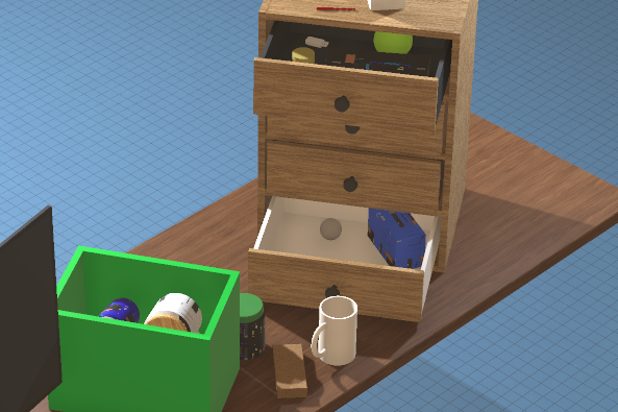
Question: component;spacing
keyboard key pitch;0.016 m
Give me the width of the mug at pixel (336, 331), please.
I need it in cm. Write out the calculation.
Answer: Distance from the camera ~ 420.1 cm
Edges: (316, 330), (356, 331)
Span in pixels = sqrt((356 - 316)**2 + (331 - 330)**2) = 40 px
Focal length ~ 2330 px
Actual span = distance from the camera * span in pixels / focal length = 420.1 * 40 / 2330 = 7.2 cm
